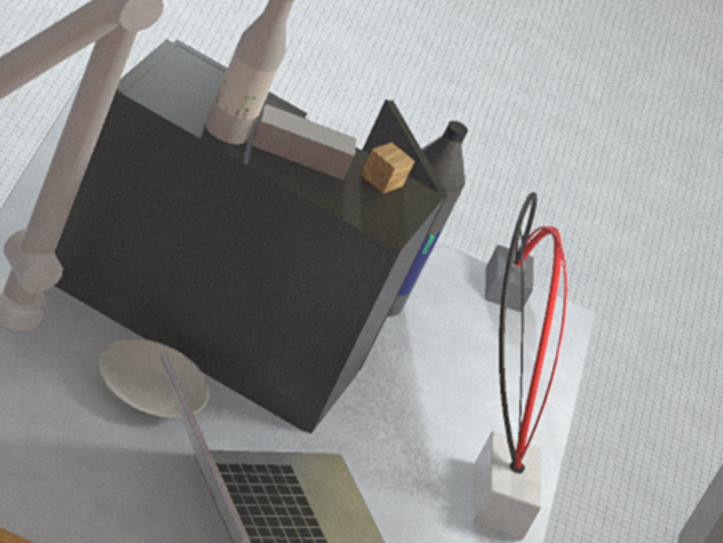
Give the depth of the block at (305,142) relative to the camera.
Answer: 3.44 m
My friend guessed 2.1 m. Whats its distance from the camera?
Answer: 3.44 m
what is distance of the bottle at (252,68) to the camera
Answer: 3.37 m
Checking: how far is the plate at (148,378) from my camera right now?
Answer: 3.52 m
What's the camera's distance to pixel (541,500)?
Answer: 3.64 m
